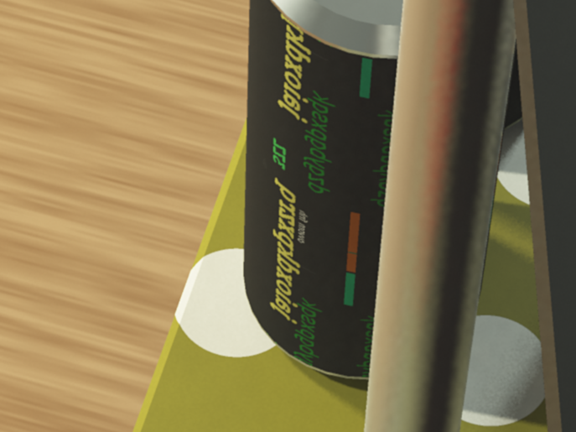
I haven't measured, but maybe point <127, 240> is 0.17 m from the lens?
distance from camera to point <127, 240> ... 1.5 m
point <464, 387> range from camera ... 0.597 m
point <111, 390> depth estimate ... 1.46 m
